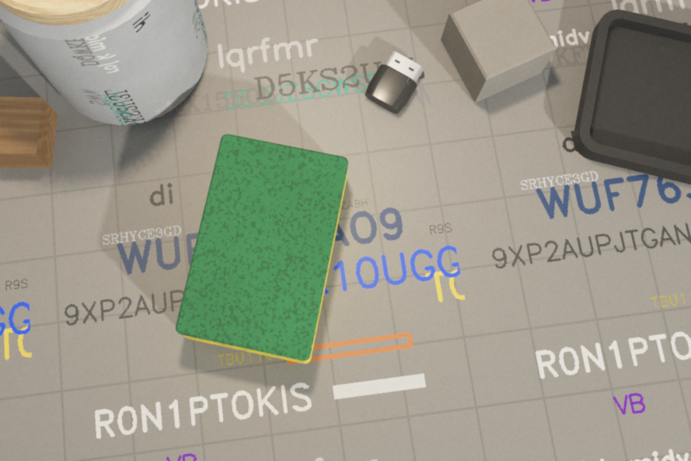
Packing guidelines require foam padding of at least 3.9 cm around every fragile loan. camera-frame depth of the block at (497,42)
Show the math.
True size ≈ 5.2 cm
Edges: (454, 65), (538, 19)
Size in pixels = √((538 - 454)² + (65 - 19)²) = 96 px
Focal length ≈ 970 px
Depth = focal length · true size / size in pixels = 970 · 5.2 / 96 = 52.5 cm
